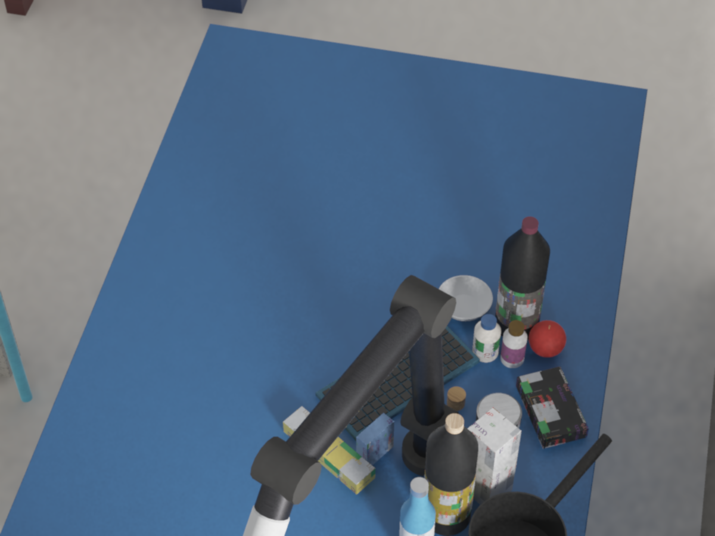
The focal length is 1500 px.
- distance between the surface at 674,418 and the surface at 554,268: 2 ft
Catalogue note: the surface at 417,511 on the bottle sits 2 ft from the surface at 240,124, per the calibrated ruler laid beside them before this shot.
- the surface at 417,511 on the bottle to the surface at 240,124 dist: 2 ft
